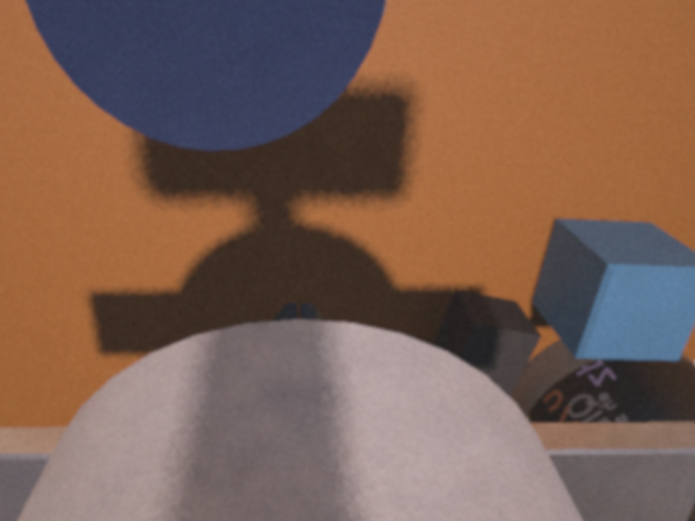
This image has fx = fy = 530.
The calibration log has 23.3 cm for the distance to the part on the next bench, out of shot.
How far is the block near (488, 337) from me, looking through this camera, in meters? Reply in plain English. Measured from the camera, the block near (488, 337) is 0.172m away.
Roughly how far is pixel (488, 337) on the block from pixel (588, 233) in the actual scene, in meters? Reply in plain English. In the real scene, pixel (488, 337) on the block and pixel (588, 233) are separated by 0.043m, point to point.
